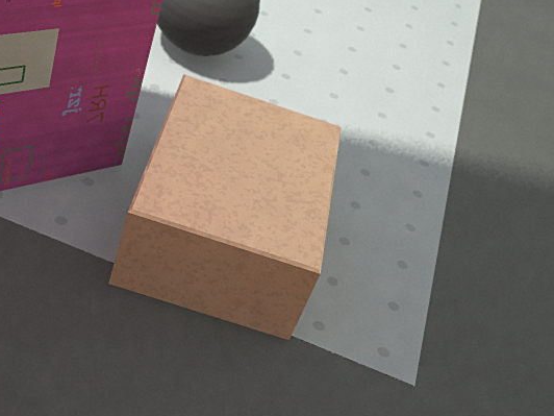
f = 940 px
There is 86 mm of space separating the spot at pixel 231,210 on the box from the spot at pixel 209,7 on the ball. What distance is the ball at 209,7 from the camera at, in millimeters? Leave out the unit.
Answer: 269
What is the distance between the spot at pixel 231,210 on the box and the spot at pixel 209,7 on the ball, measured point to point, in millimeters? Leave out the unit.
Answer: 86
